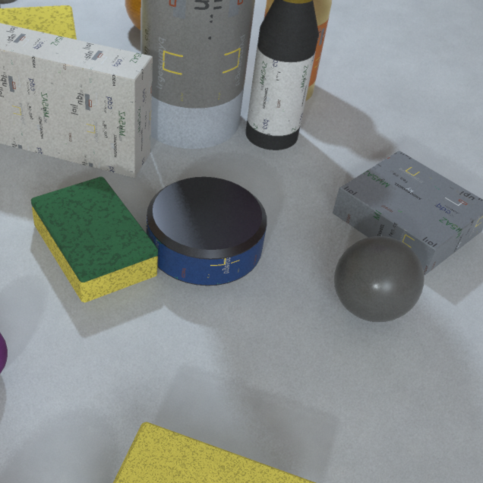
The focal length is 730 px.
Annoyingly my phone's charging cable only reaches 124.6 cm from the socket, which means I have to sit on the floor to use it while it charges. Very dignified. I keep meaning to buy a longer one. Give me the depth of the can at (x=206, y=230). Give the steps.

Physical size ≈ 8.2 cm
Edge pixels: (146, 231), (265, 231)
Apparent size = 265 - 146 = 119 px
Distance from the camera = focal length * physical size / apparent size = 730 * 8.2 / 119 = 50.3 cm
